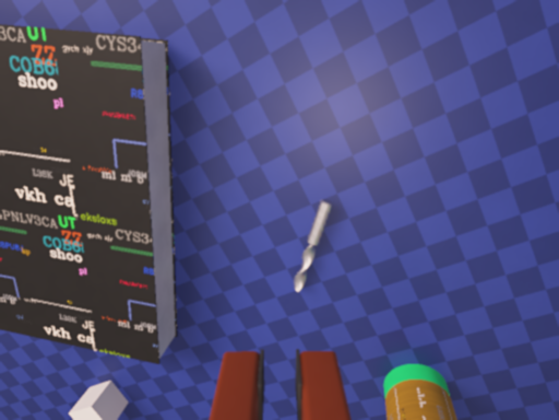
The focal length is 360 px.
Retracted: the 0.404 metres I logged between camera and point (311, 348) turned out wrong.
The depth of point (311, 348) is 0.292 metres.
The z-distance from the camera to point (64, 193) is 0.241 metres.
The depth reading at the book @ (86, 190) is 0.238 metres.
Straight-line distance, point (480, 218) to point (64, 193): 0.272 metres.
